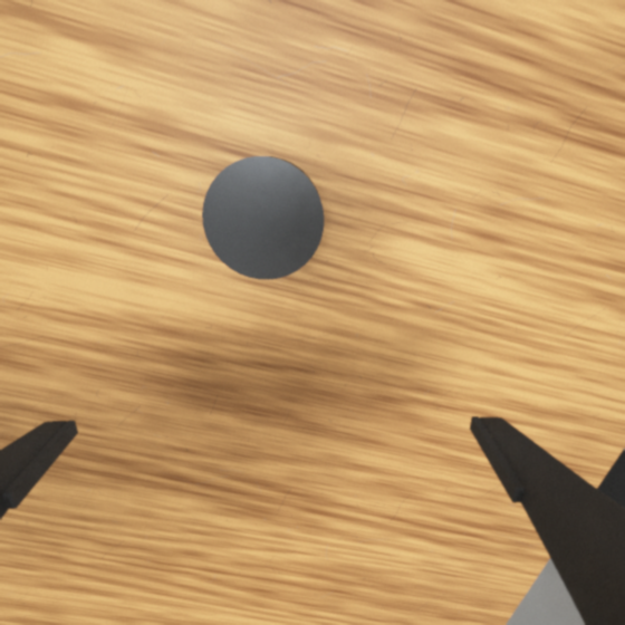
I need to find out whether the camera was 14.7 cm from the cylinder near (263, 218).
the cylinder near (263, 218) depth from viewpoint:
18 cm
